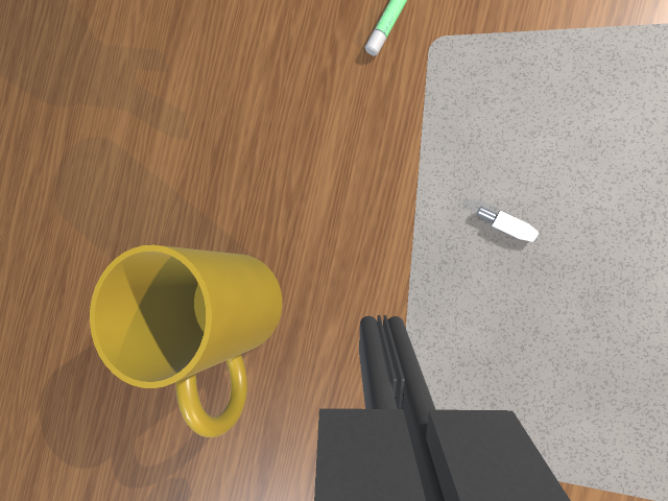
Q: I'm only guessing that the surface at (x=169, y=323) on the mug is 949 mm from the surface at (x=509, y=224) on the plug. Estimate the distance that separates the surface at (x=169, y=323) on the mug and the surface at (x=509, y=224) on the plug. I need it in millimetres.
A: I'd say 216 mm.
